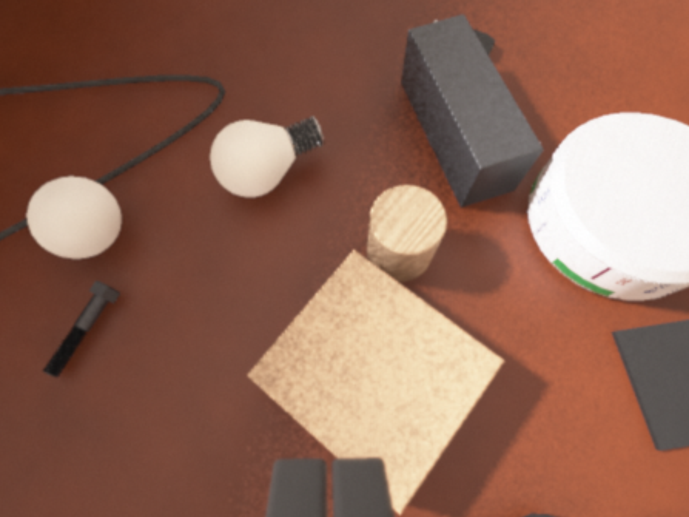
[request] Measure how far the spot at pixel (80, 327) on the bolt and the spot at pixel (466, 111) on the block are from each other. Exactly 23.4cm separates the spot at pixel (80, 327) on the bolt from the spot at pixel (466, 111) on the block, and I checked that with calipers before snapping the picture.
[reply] 23.4cm
